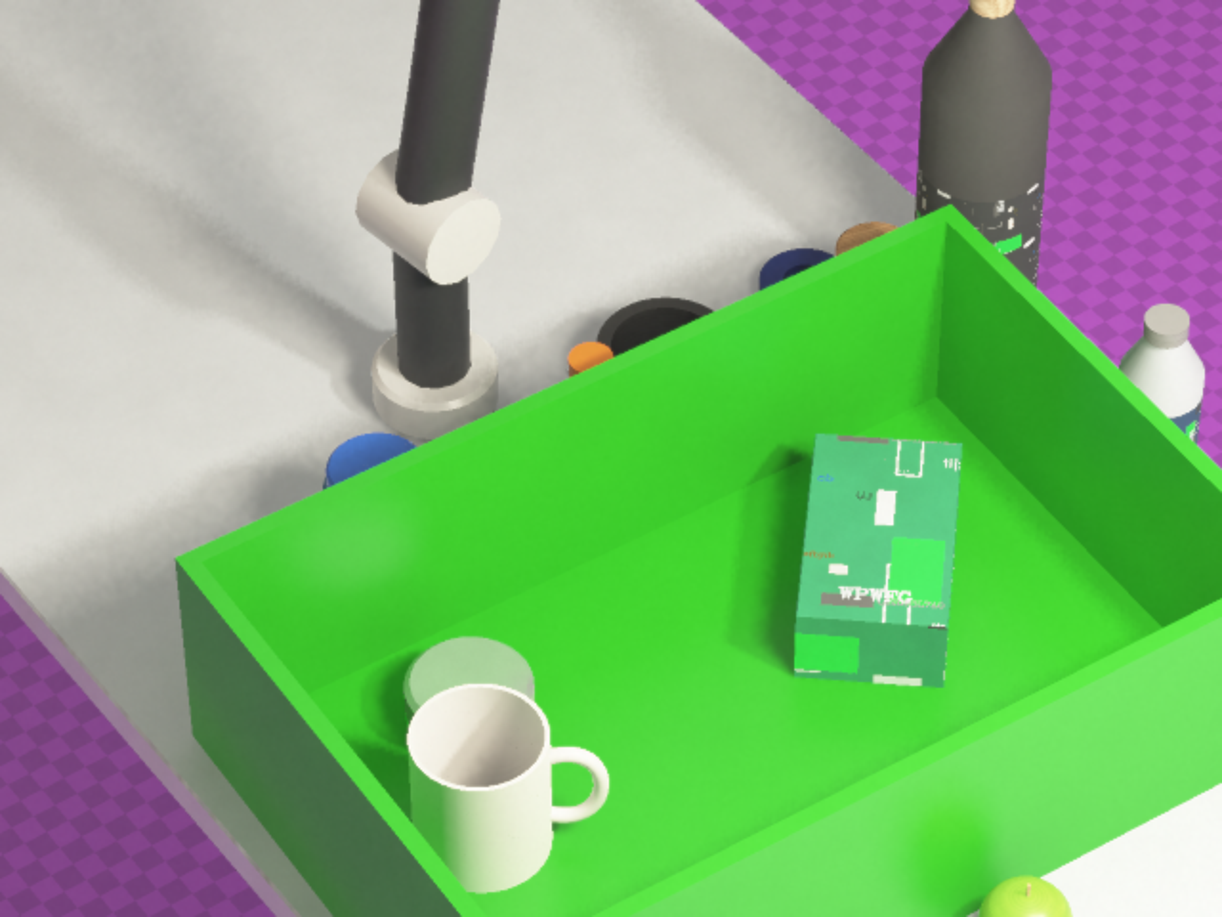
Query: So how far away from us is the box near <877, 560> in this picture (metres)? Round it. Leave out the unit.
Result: 3.3
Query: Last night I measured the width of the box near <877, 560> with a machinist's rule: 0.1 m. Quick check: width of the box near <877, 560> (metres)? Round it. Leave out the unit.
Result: 0.1
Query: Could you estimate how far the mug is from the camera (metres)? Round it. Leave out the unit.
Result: 3.3
